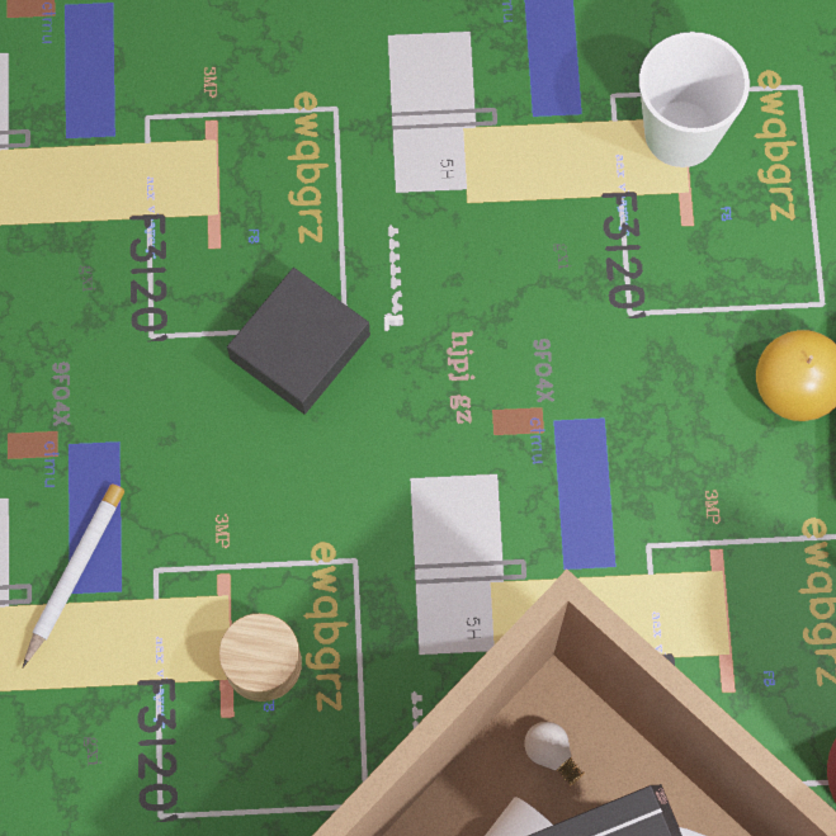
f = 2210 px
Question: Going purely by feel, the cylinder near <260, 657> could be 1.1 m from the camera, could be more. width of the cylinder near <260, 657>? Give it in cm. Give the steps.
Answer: Depth ≈ 146.4 cm
Edge pixels: (225, 673), (295, 642)
Size in pixels = √((295 - 225)² + (673 - 642)²) = 77 px
True size = depth · size in pixels / focal length = 146.4 · 77 / 2210 = 5.1 cm
